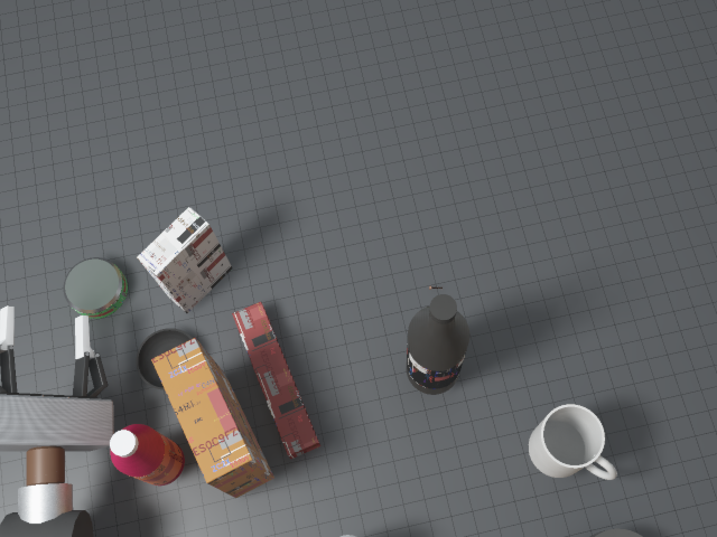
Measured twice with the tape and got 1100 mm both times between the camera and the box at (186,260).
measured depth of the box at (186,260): 1100 mm
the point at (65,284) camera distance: 1204 mm
